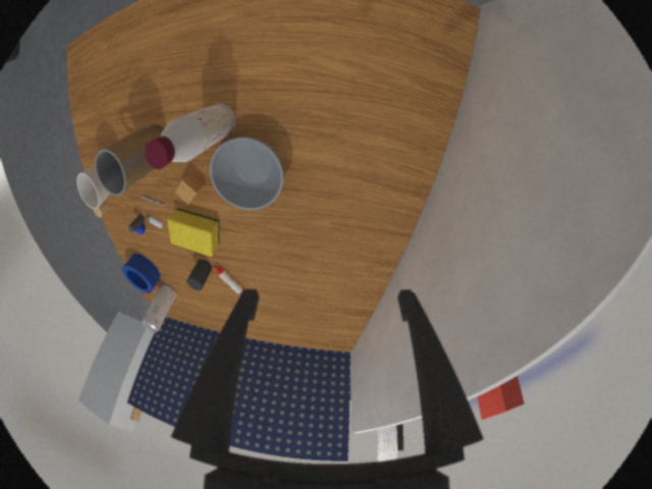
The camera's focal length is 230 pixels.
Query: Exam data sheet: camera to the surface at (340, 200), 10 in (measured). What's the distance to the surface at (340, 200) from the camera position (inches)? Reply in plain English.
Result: From what you told me, 10 in.
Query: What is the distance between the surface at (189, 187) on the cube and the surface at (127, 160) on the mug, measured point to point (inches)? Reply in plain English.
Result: Straight line: 3.3 in.
